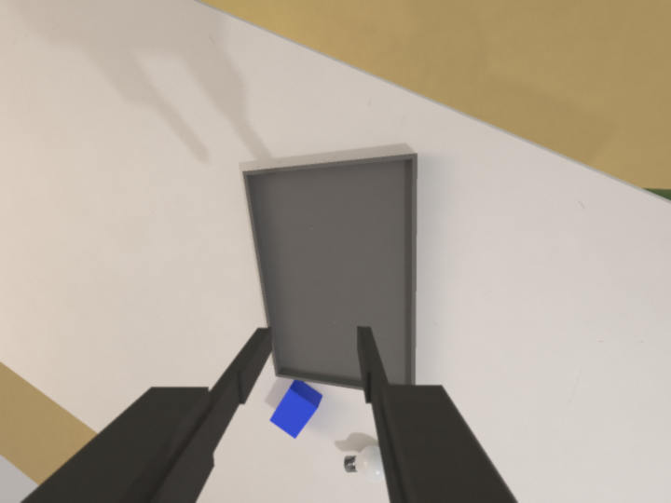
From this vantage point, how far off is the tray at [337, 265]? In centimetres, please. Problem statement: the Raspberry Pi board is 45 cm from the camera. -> 22.1 cm
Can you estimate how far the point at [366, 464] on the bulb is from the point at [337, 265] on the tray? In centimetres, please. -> 20 cm
